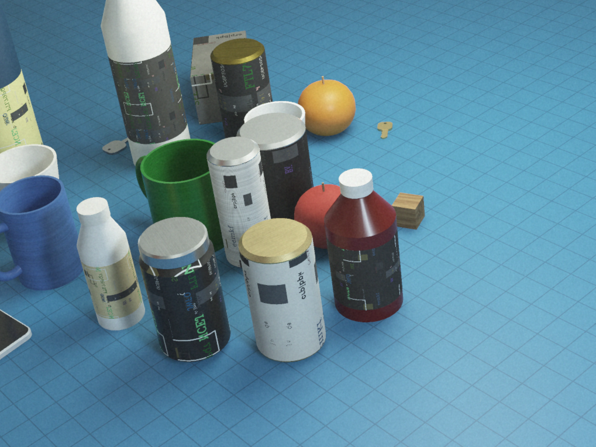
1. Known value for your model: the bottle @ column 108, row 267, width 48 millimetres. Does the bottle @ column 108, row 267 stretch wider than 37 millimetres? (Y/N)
Y
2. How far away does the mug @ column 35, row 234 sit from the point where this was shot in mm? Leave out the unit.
1108
